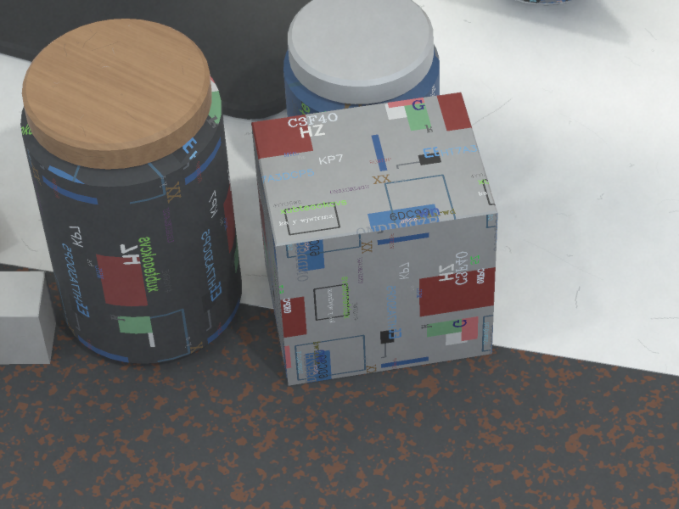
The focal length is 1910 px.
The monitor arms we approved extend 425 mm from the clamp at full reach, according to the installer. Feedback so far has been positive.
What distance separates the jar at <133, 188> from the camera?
794 mm

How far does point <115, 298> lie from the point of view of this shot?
848 mm

